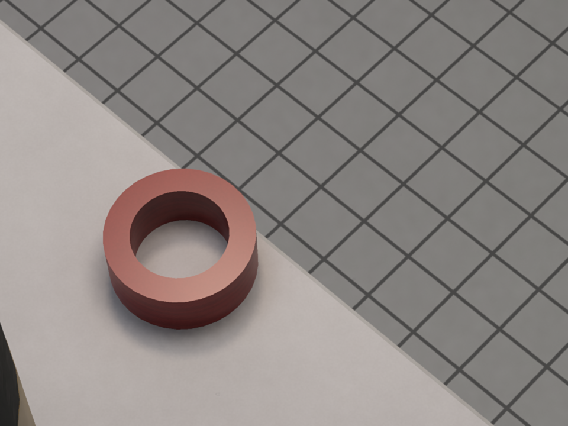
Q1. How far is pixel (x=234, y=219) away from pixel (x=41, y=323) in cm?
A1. approx. 7.1 cm

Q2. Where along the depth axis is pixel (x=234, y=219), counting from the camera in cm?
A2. approx. 60.5 cm

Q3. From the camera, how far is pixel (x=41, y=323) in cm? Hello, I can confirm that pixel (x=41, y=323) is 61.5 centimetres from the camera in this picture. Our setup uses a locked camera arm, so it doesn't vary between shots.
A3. 61.5 cm

